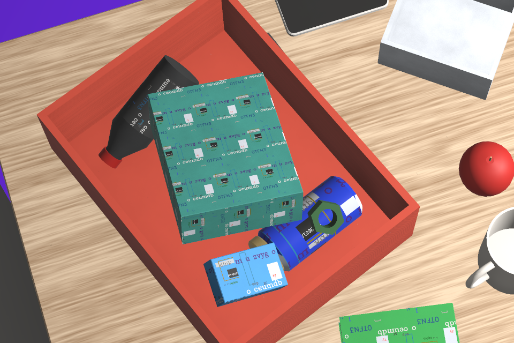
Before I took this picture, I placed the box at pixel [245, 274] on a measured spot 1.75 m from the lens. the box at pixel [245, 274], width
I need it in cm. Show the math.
Distance: about 175.0 cm, as given
Opposite edges: (239, 252), (252, 296)
Size in pixels = sqrt((252 - 239)^2 + (296 - 252)^2) = 46 px
Focal length: about 1420 px
Real size = distance * size in pixels / focal length = 175.0 * 46 / 1420 = 5.7 cm
